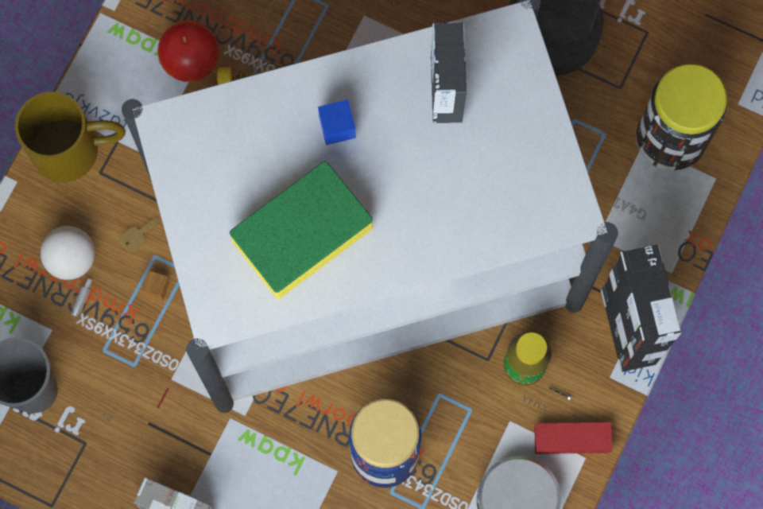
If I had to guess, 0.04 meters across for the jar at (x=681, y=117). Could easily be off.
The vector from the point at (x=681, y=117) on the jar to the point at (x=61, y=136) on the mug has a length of 0.67 meters.
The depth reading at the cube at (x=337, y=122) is 1.63 meters.
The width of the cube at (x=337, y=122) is 0.03 meters.
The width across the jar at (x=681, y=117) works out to 0.07 meters.
